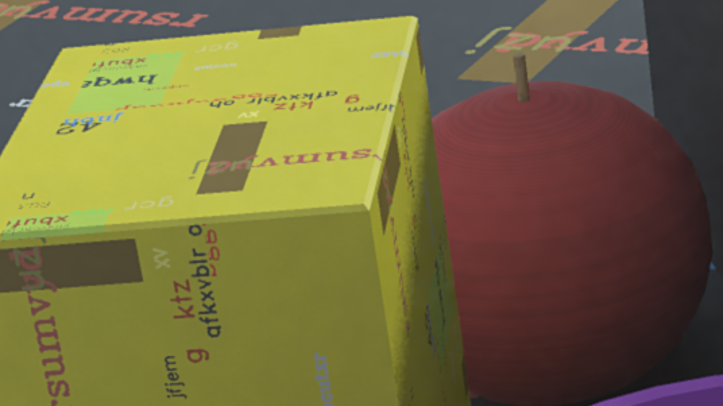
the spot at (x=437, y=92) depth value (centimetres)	73.4
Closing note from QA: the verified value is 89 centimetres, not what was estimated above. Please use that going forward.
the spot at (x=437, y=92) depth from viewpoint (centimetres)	89
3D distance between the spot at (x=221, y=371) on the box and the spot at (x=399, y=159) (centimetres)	5.6
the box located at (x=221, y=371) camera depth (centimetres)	46.3
